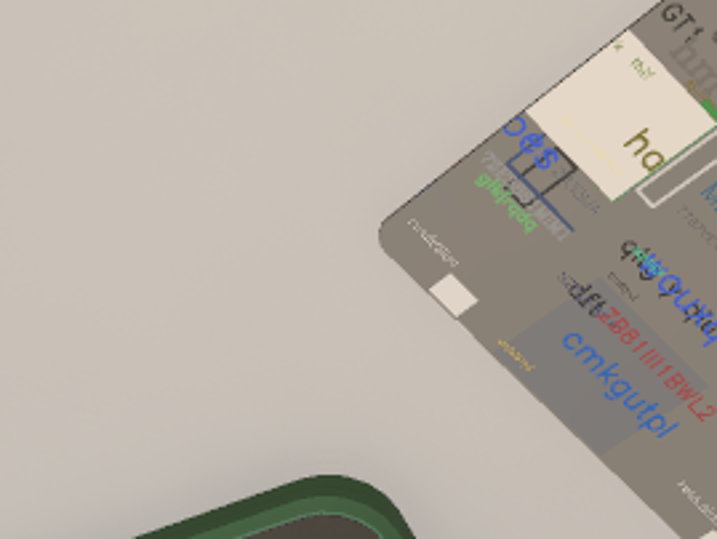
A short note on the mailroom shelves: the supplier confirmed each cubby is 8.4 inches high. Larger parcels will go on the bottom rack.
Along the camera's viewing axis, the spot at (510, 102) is 8 inches out.
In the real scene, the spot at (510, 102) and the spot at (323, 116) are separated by 0.9 inches, point to point.
